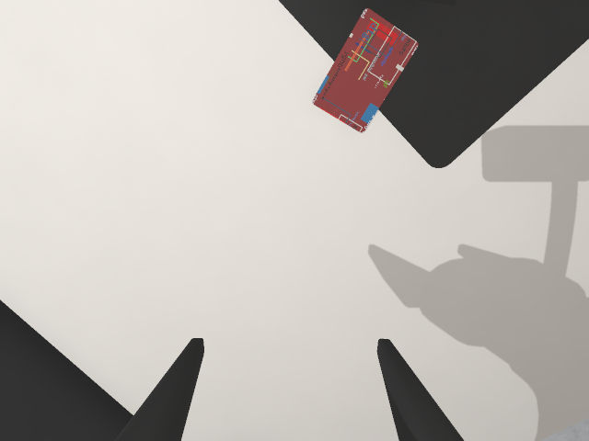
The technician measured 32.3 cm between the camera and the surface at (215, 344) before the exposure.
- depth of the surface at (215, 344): 32.3 cm
